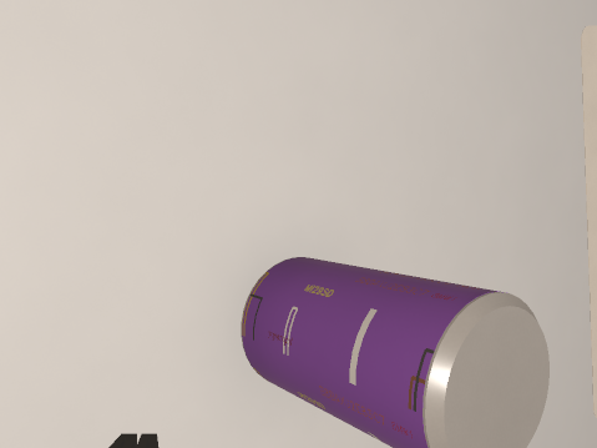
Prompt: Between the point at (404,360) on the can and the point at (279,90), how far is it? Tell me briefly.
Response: They're about 15.1cm apart.

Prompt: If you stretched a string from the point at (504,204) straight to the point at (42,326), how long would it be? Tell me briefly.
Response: approx 30.2cm

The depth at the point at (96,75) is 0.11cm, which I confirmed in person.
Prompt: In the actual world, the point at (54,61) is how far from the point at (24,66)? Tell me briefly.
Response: Around 1.1cm, point to point.

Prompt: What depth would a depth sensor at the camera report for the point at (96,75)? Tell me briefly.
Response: That 0.11cm doesn't fit this picture. I'd estimate 22.5cm.

